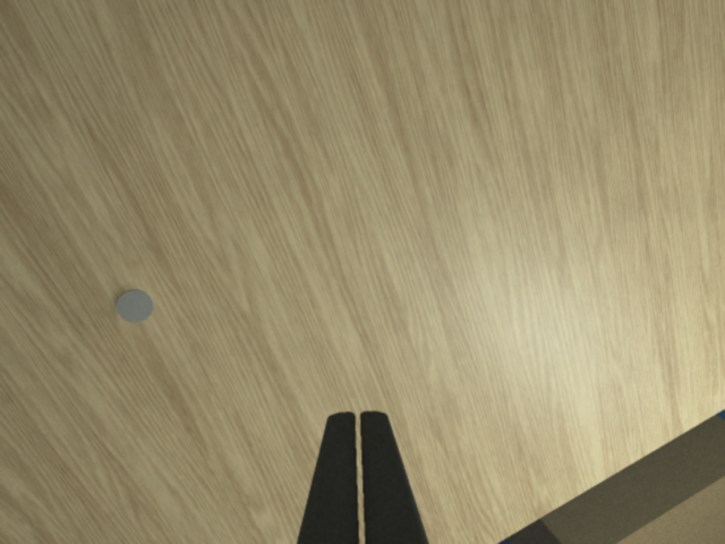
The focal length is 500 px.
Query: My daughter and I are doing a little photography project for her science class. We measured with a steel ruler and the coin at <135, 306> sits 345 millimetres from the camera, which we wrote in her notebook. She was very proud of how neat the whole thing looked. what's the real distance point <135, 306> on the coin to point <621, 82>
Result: 415 millimetres
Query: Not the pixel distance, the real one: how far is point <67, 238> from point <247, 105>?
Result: 143 millimetres
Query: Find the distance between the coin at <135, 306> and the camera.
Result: 345 millimetres
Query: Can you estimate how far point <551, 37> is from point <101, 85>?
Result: 319 millimetres
